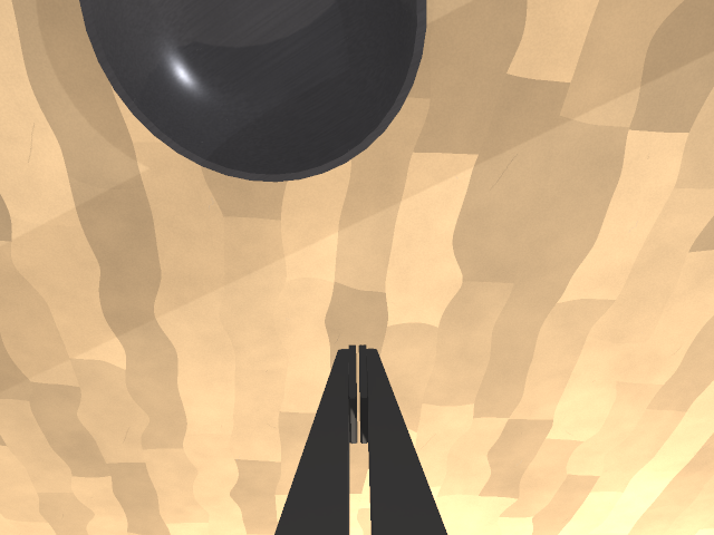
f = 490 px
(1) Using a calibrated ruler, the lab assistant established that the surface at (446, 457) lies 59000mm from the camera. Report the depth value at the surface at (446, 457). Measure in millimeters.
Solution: Roughly 337mm. The 59000mm figure must have the wrong number or unit.
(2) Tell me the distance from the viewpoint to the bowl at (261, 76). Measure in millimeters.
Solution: 181mm
